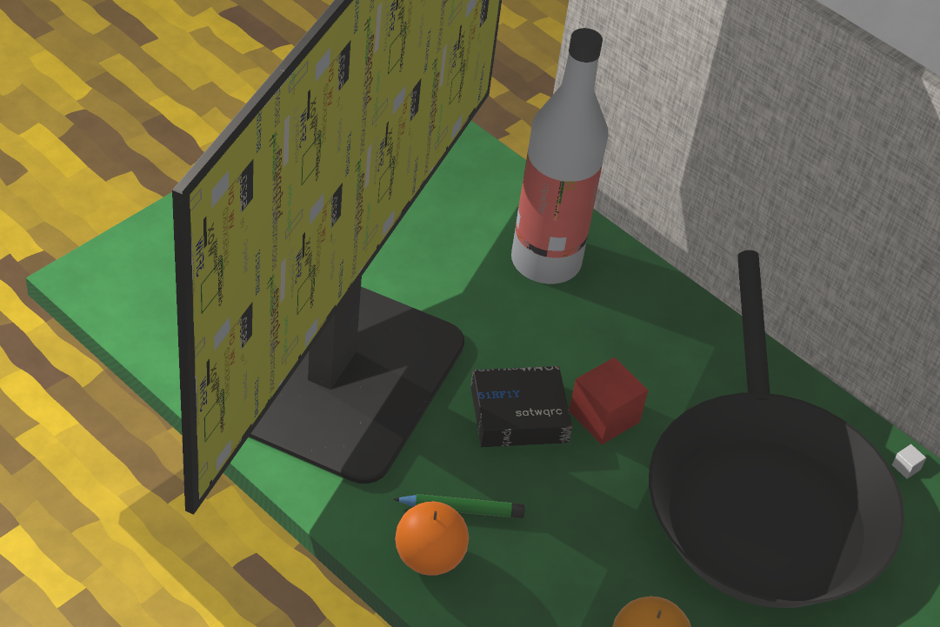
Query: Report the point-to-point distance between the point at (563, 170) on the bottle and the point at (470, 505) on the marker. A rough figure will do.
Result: 1 foot
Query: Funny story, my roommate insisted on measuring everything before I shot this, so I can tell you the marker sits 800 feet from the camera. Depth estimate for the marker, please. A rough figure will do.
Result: About 5 feet, going by the photo. Is 800 feet a typo?
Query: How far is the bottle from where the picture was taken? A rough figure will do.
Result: 6 feet
